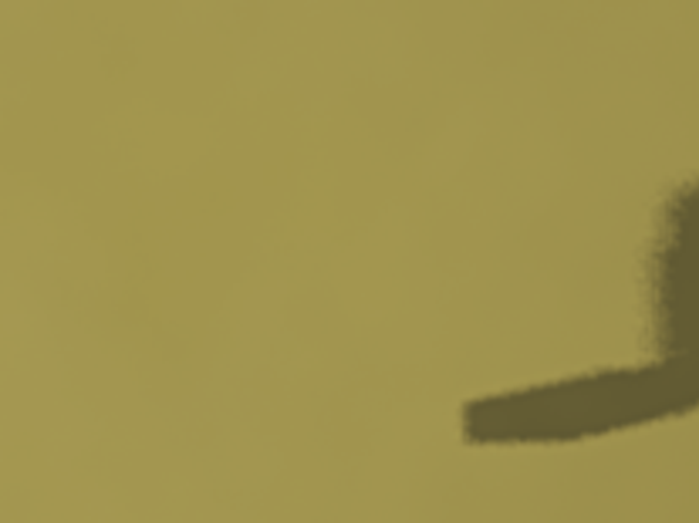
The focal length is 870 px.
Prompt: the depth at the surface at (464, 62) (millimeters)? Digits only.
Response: 121

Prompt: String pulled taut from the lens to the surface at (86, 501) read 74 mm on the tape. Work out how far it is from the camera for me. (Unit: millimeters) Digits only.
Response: 74

